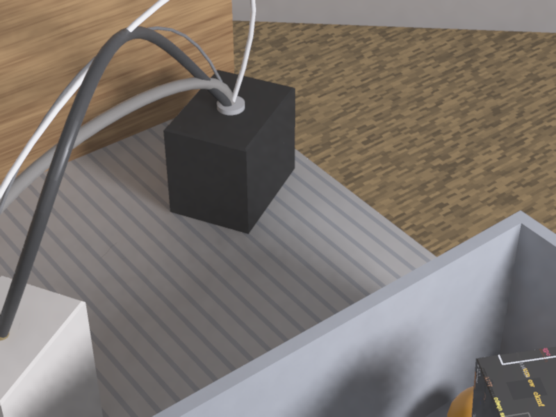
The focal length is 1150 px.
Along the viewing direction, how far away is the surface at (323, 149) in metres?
2.821

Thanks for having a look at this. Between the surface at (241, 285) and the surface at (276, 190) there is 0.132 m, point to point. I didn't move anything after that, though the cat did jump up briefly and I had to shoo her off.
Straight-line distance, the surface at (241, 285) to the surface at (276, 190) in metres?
0.132

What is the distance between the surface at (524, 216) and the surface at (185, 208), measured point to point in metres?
0.366

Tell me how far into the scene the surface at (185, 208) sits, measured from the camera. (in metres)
1.097

